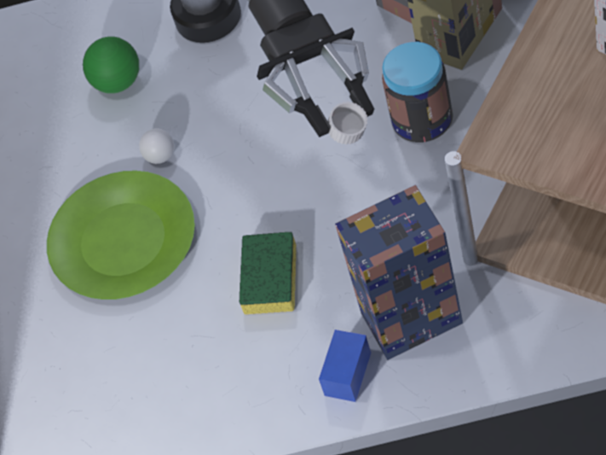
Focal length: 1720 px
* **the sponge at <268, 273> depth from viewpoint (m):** 1.82
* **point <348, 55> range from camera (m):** 2
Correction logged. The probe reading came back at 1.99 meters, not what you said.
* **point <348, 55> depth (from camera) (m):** 1.99
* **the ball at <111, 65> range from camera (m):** 1.97
